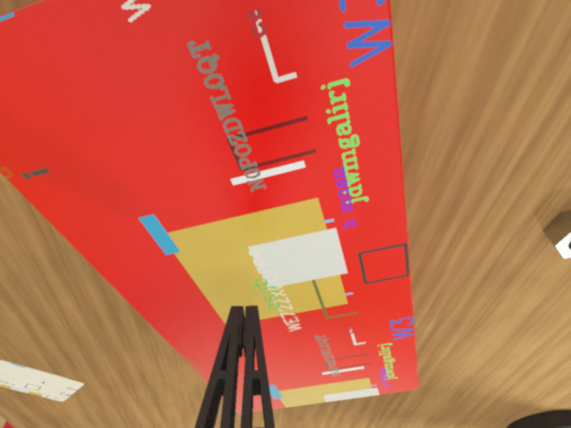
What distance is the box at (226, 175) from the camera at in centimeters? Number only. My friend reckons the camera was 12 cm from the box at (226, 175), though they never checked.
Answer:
11.4
